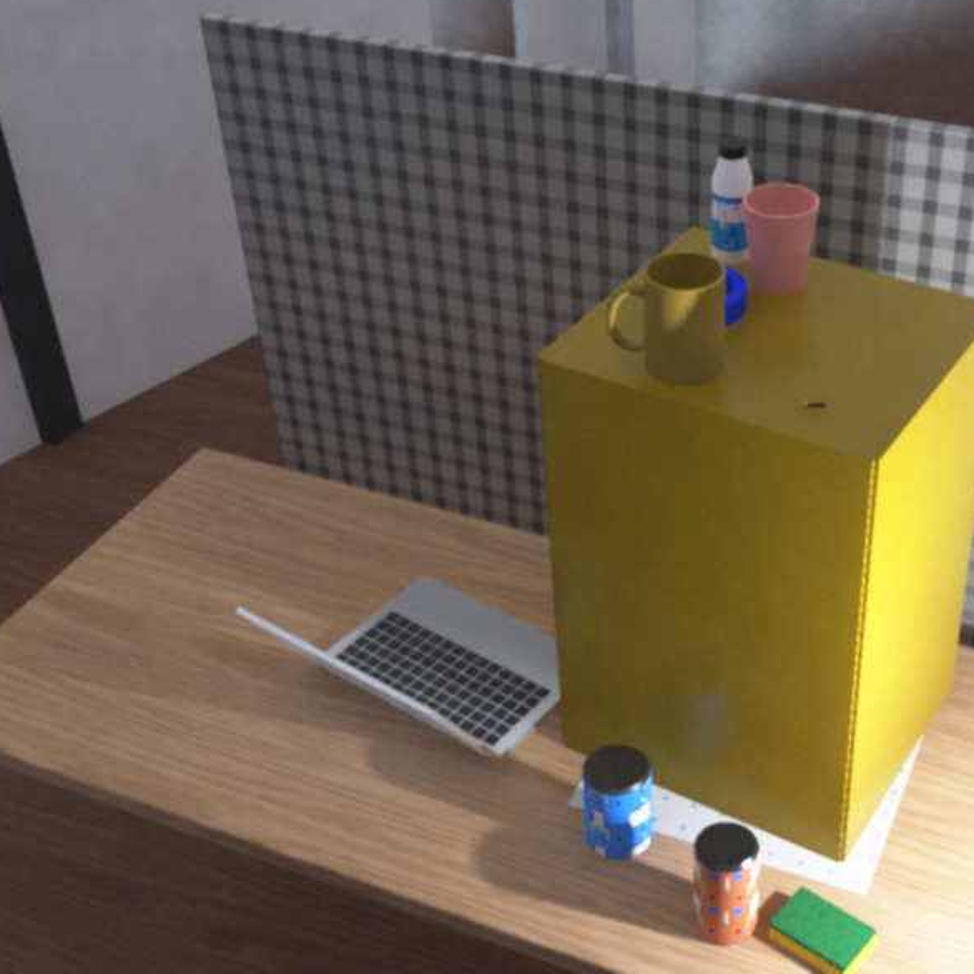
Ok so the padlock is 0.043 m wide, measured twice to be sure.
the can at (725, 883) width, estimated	0.06 m.
